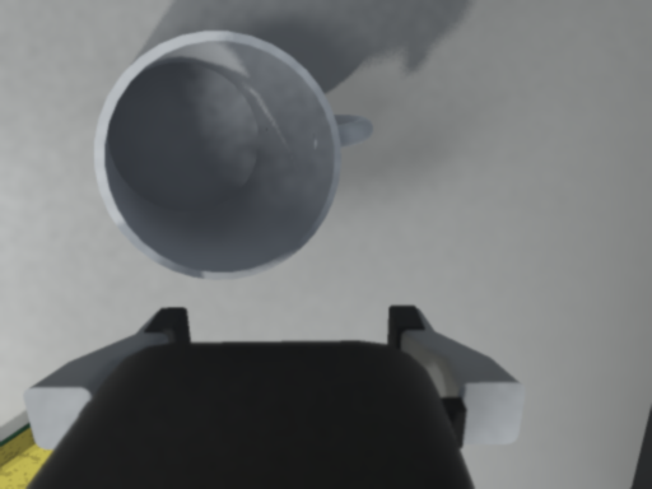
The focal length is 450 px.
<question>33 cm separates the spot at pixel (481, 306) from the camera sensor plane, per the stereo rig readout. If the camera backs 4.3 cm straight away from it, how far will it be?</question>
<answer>37.3 cm</answer>
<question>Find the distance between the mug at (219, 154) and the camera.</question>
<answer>22 cm</answer>
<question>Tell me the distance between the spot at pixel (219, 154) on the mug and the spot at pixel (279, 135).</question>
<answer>4 cm</answer>
